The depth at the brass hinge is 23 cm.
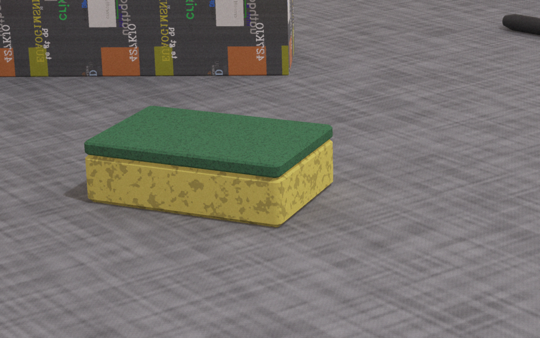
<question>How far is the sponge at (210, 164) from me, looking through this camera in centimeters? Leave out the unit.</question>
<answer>62.9</answer>
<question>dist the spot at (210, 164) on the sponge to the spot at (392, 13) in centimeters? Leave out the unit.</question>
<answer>40.7</answer>
